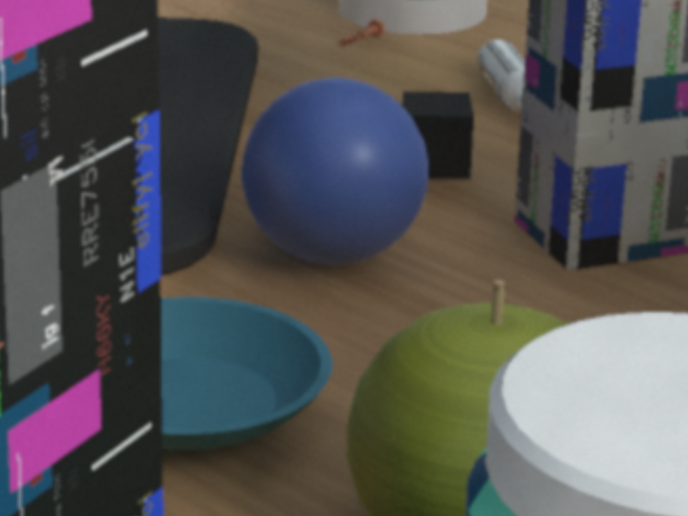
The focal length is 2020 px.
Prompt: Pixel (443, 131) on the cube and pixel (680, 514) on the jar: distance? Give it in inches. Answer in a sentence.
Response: From pixel (443, 131) on the cube to pixel (680, 514) on the jar it is 15.1 inches.

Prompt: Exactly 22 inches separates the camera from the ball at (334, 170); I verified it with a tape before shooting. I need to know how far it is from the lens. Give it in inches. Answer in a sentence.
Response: The range from the camera to the ball at (334, 170) is 22 inches.

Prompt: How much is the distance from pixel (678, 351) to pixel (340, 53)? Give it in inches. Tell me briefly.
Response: Straight-line distance, pixel (678, 351) to pixel (340, 53): 17.5 inches.

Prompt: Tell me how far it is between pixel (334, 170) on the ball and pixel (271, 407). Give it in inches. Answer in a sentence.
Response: Measured point to point, pixel (334, 170) on the ball and pixel (271, 407) are 3.2 inches apart.

